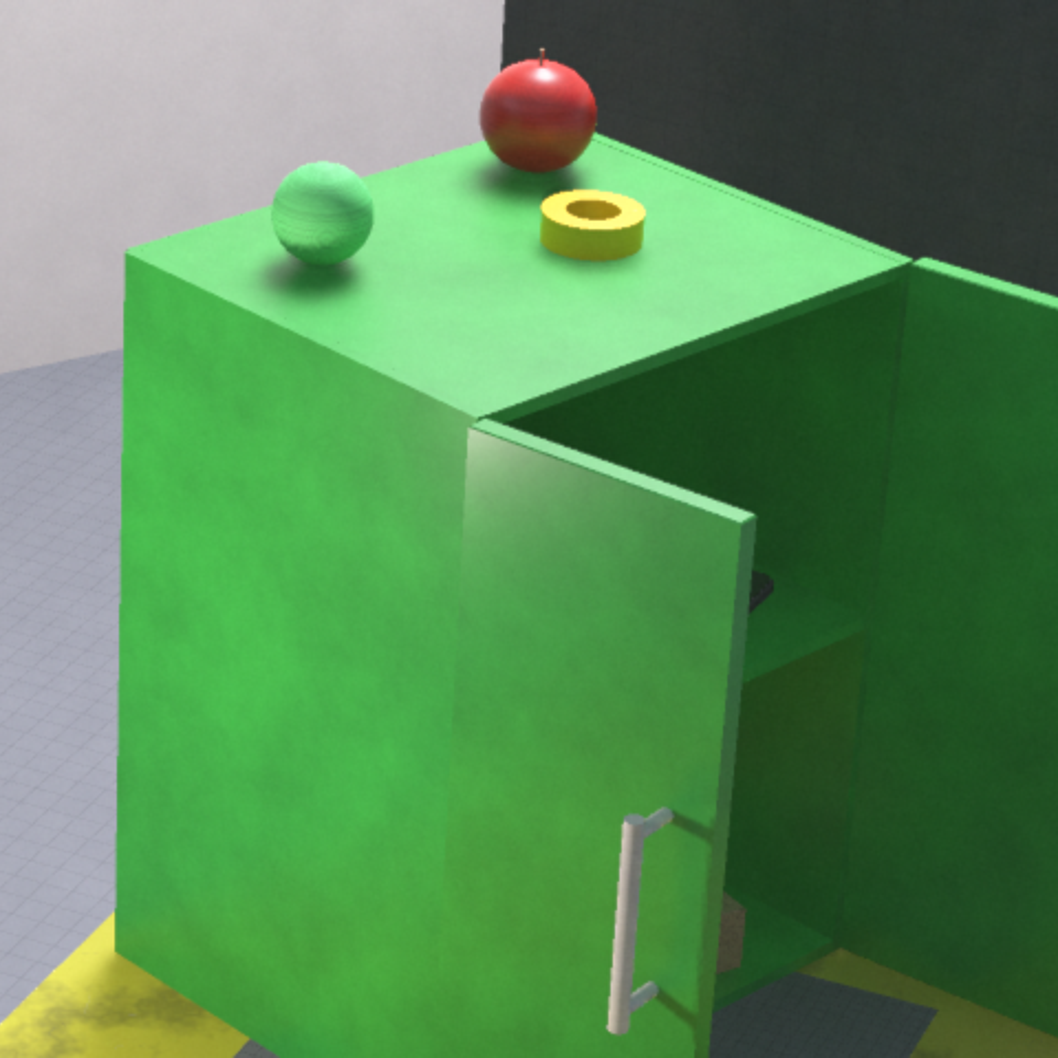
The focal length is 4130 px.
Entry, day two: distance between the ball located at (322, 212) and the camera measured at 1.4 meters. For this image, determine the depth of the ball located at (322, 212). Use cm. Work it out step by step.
Depth: about 140.0 cm (your figure)
Answer: 140.0 cm
